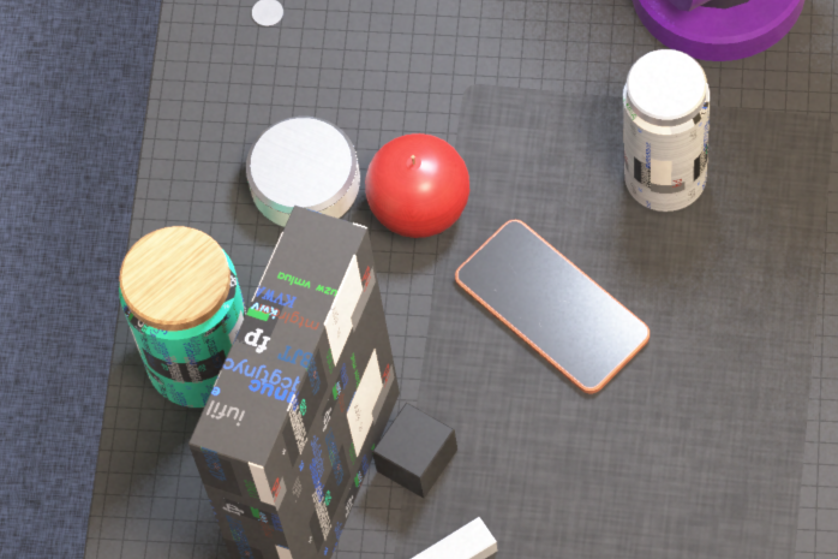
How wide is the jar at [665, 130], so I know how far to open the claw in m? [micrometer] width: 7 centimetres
0.07 m.

